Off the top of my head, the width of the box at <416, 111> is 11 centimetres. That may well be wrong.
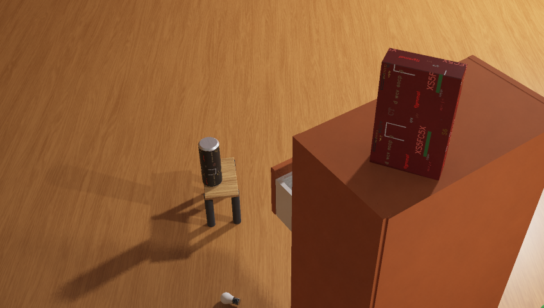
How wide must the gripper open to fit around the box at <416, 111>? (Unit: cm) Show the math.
Depth ≈ 82.9 cm
Opposite edges: (377, 105), (454, 122)
Size in the image = √((454 - 377)² + (122 - 105)²) = 79 px
Focal length ≈ 630 px
True size = depth · size in the image / focal length = 82.9 · 79 / 630 = 10.4 cm
